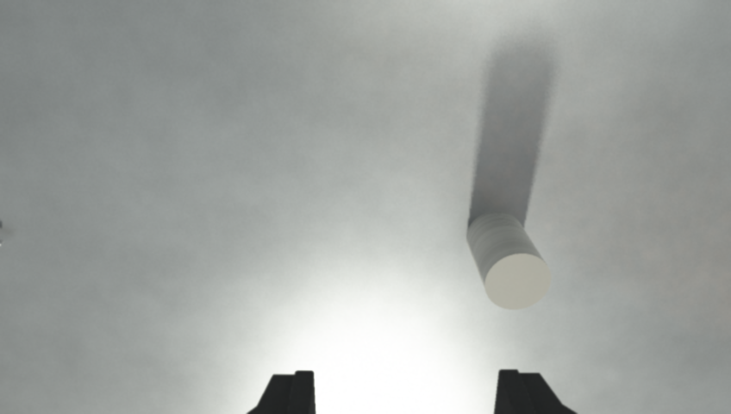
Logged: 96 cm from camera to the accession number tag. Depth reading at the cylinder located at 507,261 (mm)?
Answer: 227 mm
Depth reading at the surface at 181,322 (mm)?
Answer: 294 mm
